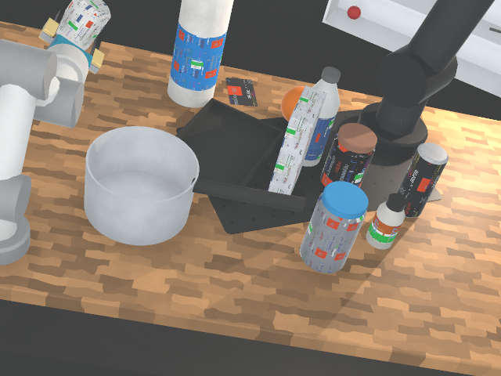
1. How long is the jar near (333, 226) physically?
5.8 inches
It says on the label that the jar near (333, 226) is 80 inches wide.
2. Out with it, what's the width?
Roughly 2.8 inches. The 80 inches figure must have the wrong number or unit.
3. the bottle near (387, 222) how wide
1.7 inches
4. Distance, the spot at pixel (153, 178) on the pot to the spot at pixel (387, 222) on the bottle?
15.2 inches
